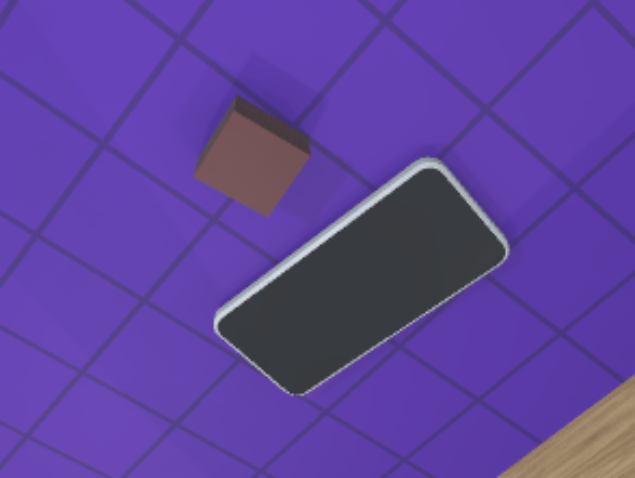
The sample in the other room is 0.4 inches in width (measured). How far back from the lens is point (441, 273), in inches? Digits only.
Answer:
15.7
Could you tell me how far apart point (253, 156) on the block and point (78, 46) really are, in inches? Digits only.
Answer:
3.3
